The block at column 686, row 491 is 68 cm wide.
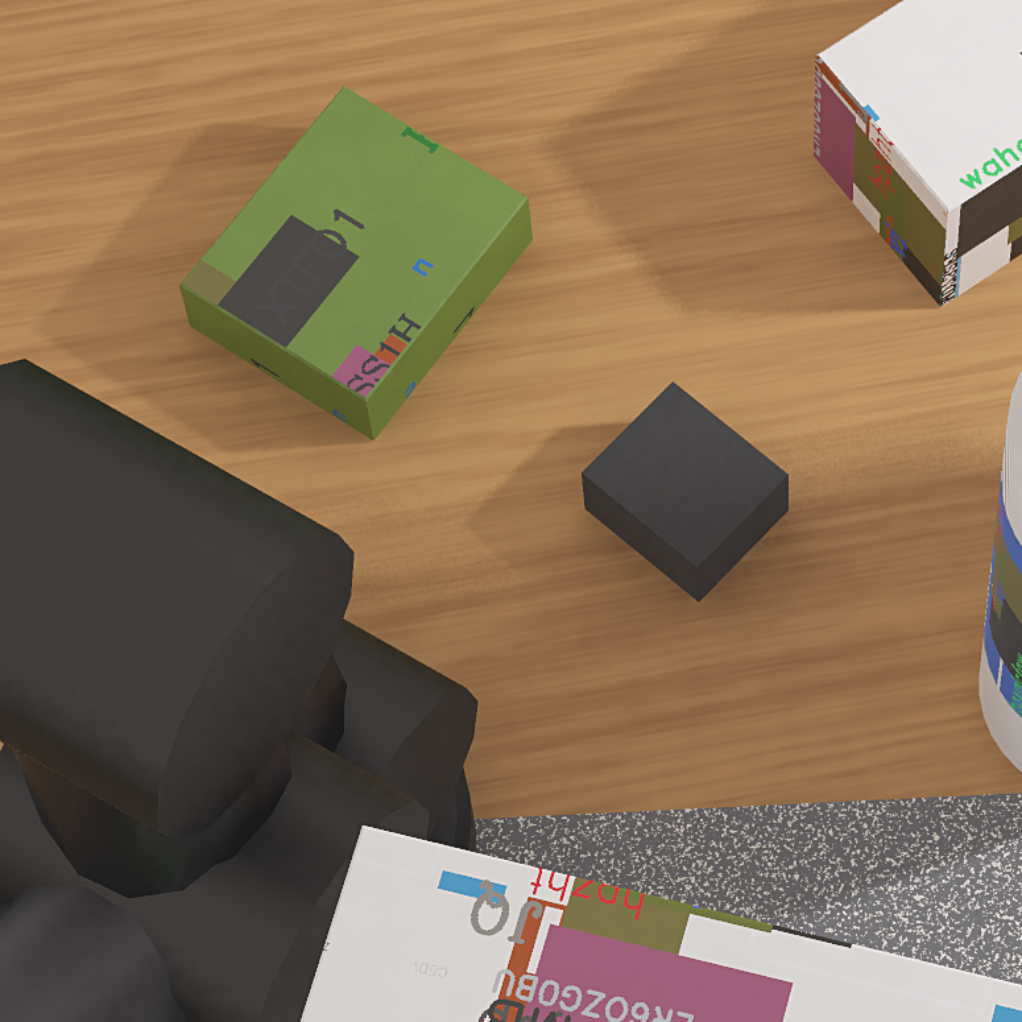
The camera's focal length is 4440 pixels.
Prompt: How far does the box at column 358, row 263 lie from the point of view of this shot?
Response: Roughly 139 cm

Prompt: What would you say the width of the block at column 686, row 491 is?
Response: Roughly 5 cm. The 68 cm figure must have the wrong number or unit.

